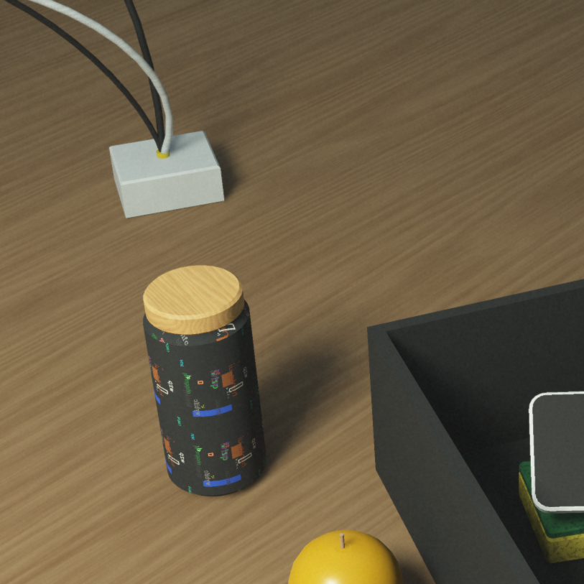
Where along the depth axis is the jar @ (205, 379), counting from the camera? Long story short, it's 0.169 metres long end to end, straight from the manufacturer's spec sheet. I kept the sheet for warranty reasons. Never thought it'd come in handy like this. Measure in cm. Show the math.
Actual size ≈ 16.9 cm (your figure)
Edge pixels: (190, 266), (216, 495)
Apparent size = sqrt((216 - 190)^2 + (495 - 266)^2) = 230 px
Focal length ≈ 1470 px
Depth = focal length * actual size / apparent size = 1470 * 16.9 / 230 = 108.0 cm
